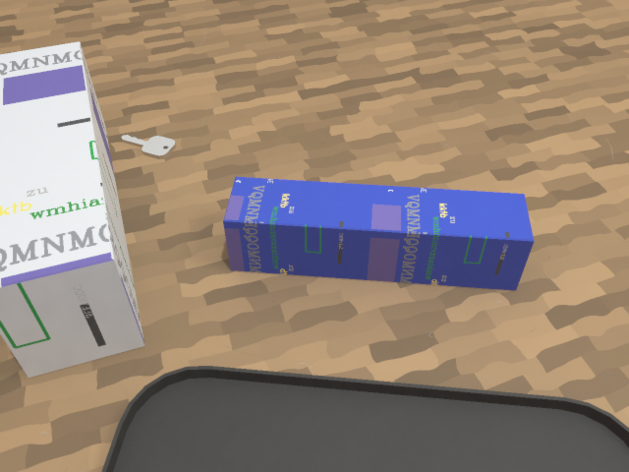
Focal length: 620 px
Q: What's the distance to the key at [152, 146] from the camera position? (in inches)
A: 18.7 inches
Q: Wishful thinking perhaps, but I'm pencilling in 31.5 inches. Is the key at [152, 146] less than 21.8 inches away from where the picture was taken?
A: Yes
